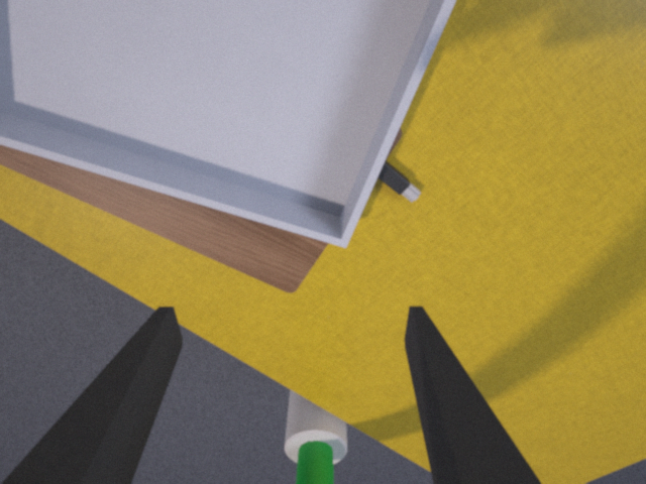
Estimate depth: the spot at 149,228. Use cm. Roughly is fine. 40 centimeters.
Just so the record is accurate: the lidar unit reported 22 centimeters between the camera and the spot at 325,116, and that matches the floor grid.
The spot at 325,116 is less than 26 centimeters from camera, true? Yes.
